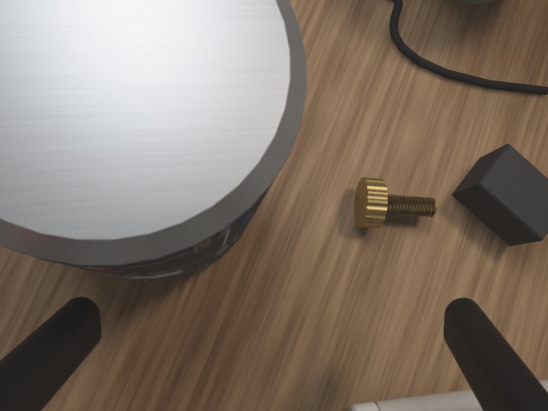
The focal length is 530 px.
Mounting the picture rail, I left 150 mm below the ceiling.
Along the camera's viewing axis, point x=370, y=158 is 216 mm out.
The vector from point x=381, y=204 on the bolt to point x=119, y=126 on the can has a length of 120 mm.
